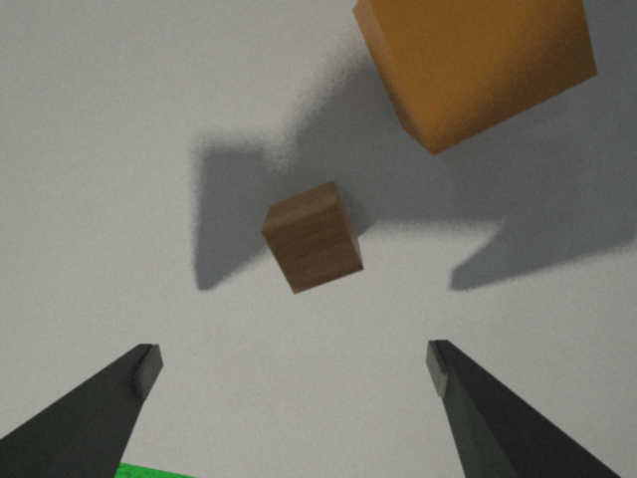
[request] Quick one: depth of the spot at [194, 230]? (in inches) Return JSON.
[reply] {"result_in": 6.4}
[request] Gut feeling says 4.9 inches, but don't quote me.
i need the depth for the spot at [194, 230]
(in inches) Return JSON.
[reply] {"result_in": 6.4}
